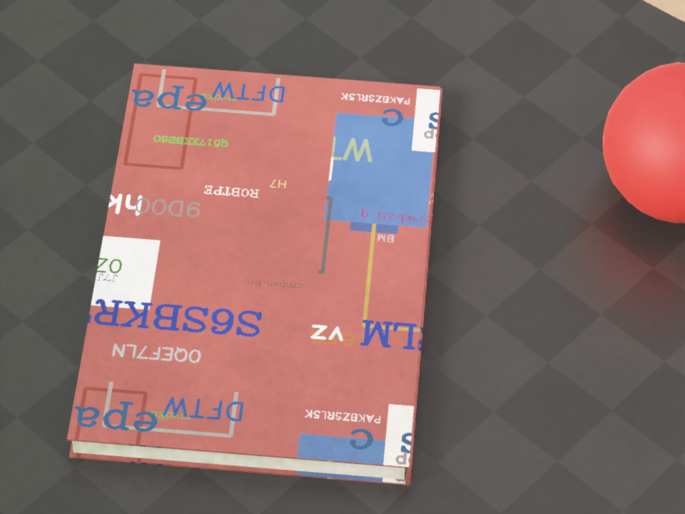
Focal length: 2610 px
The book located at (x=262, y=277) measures 138 mm across.
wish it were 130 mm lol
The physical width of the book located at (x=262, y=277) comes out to 138 mm.
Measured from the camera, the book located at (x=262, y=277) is 1093 mm away.
